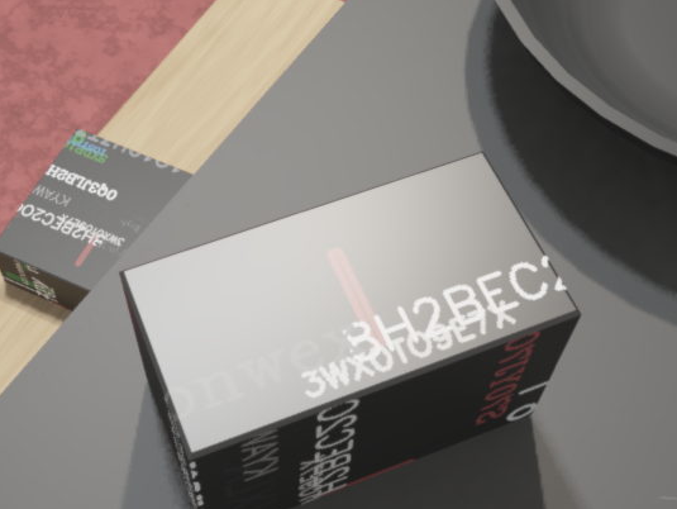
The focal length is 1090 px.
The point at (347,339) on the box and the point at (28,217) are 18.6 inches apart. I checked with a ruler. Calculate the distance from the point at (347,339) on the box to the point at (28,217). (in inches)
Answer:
18.6 inches
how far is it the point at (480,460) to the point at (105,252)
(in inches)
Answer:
16.6 inches
